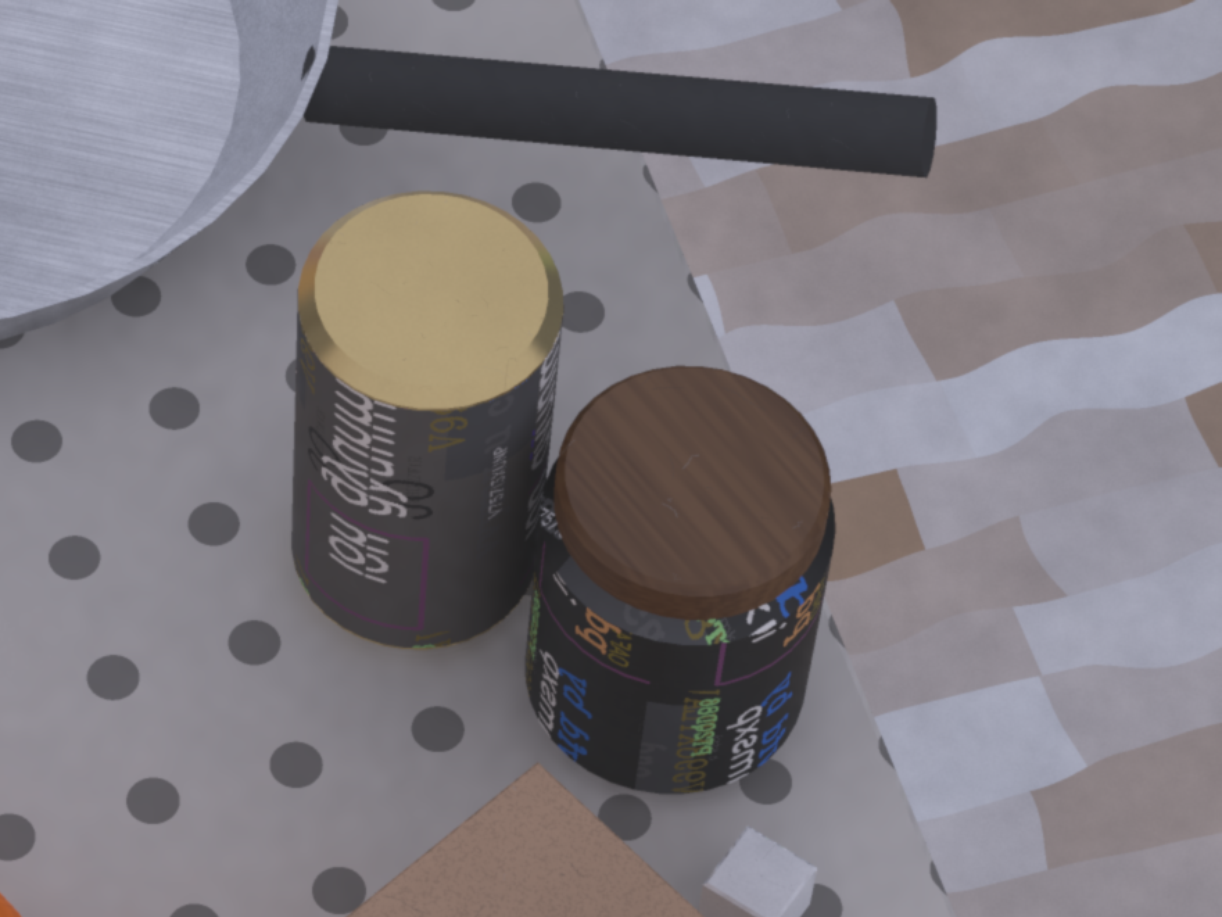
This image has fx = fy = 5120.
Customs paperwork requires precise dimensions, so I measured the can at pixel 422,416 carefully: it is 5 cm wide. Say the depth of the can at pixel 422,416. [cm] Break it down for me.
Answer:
True size ≈ 5.0 cm (given)
Edge pixels: (294, 417), (551, 423)
Size in pixels = √((551 − 294)² + (423 − 417)²) = 257 px
Distance = focal length × true size / size in pixels = 5120 × 5.0 / 257 = 99.6 cm
